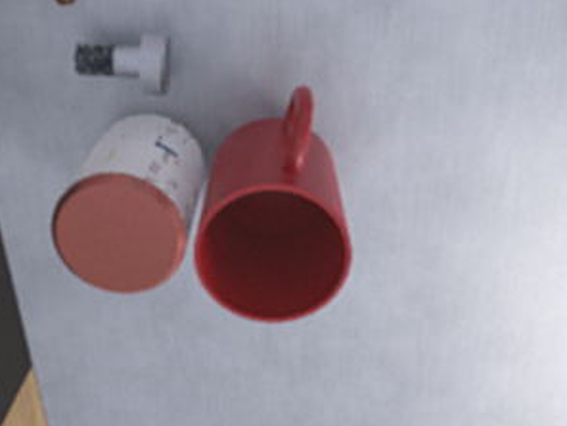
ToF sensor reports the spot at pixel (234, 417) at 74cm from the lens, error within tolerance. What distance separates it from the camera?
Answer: 74cm
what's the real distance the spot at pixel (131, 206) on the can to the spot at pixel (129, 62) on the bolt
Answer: 13.6cm
